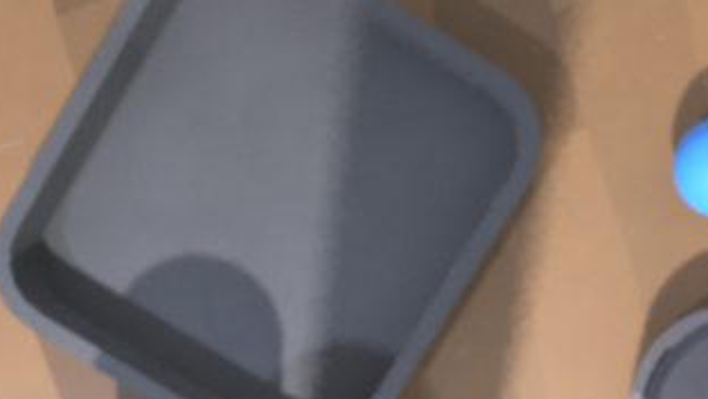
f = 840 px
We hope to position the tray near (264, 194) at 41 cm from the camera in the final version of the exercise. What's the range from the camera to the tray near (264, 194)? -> approximately 36.4 cm
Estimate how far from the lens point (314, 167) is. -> approximately 36.2 cm
